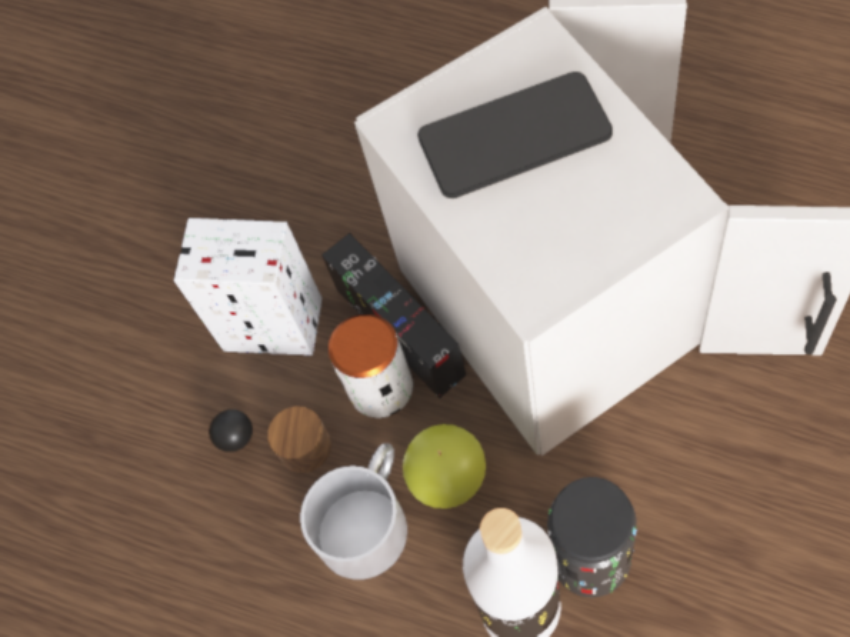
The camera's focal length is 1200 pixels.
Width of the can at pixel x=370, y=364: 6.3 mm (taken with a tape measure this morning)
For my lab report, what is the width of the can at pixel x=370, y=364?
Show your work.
6.3 mm can't be right, so I'll go by the picture.
Depth ≈ 113.7 cm
Edge pixels: (341, 381), (401, 351)
Apparent size = √((401 − 341)² + (381 − 351)²) = 67 px
Real size = depth × apparent size ÷ focal length = 113.7 × 67 ÷ 1200 = 6.3 cm
